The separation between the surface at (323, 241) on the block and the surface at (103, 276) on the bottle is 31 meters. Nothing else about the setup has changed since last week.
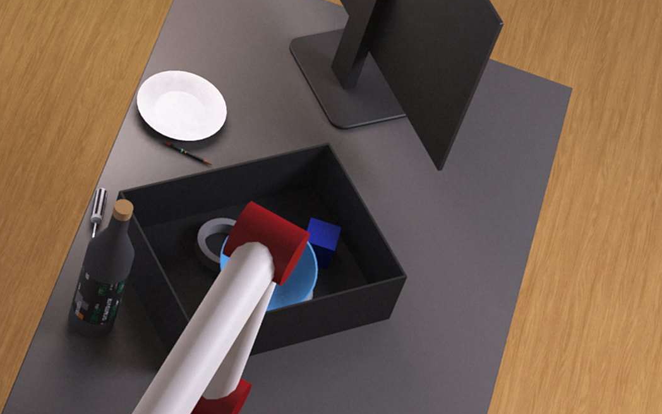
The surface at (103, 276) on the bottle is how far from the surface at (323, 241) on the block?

Roughly 0.46 meters. The 31 meters figure must have the wrong number or unit.

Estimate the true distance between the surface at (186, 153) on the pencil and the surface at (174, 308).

0.42 meters

